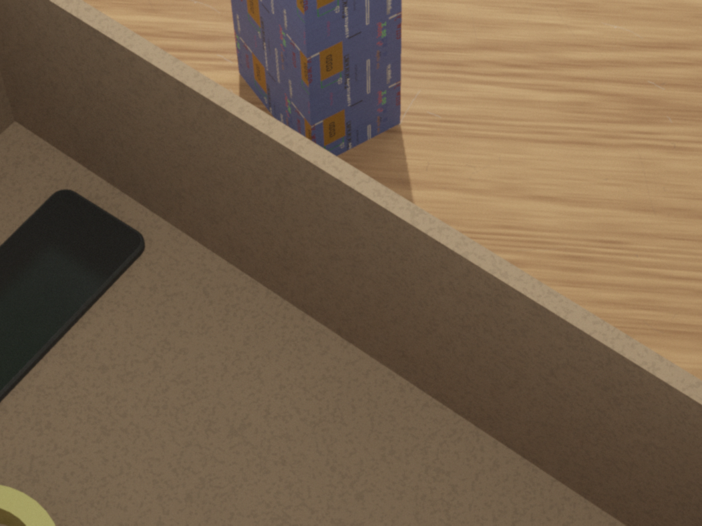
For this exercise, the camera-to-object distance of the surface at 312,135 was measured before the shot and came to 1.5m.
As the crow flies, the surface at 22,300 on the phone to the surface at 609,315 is 0.509m.
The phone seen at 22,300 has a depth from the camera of 1.45m.
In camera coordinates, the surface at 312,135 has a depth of 1.5m.
